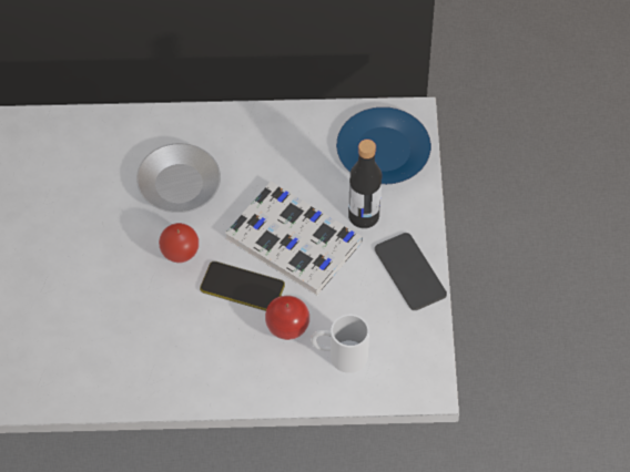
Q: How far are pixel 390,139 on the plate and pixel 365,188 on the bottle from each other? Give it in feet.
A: 0.8
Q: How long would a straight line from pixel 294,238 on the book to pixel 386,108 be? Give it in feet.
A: 1.2
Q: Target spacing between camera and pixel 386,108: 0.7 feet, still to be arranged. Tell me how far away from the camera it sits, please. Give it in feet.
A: 15.6
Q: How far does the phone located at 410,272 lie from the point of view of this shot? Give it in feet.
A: 15
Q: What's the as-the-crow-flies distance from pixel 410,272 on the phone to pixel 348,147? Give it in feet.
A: 1
